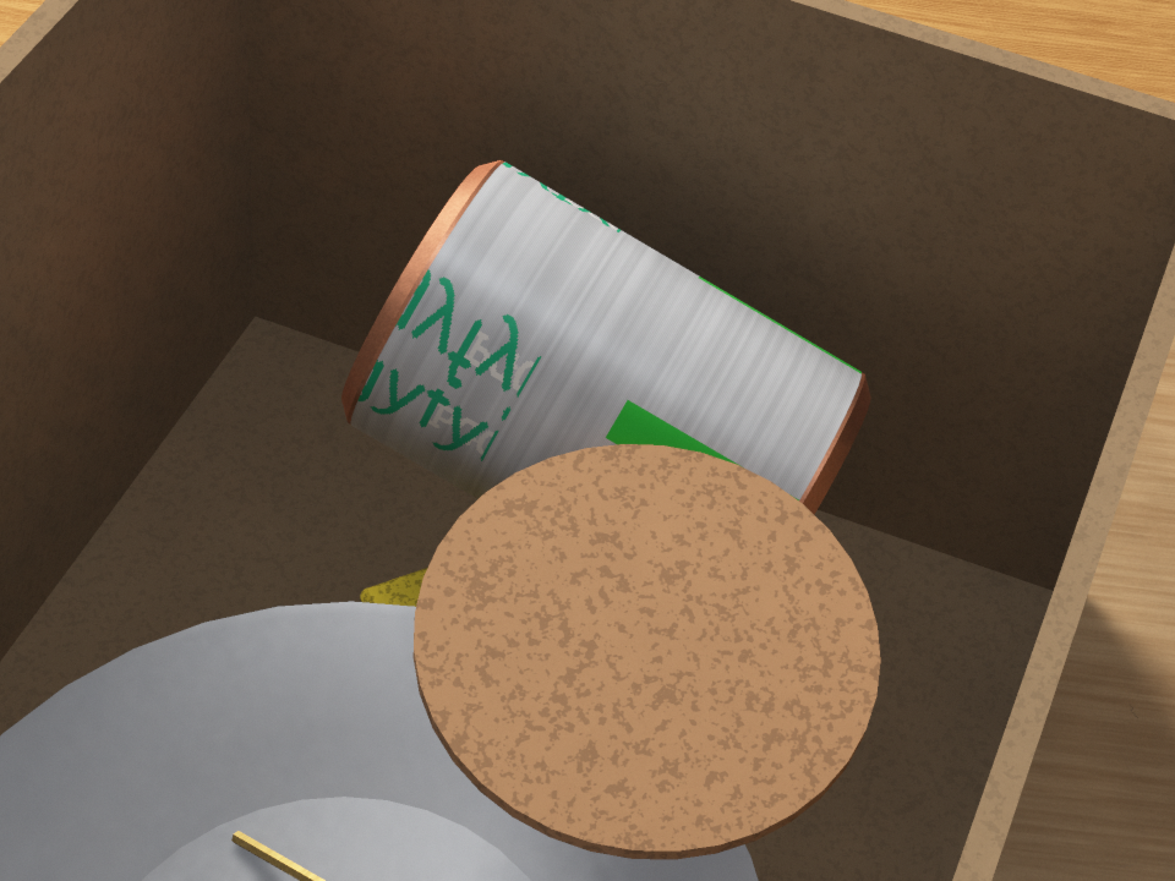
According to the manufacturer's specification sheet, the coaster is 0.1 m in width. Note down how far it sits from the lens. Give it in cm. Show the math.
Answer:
Actual span ≈ 10.0 cm (as stated)
Opposite edges: (414, 652), (879, 652)
Apparent span = 879 - 414 = 465 px
Focal length ≈ 2470 px
Depth = focal length * actual span / apparent span = 2470 * 10.0 / 465 = 53.1 cm
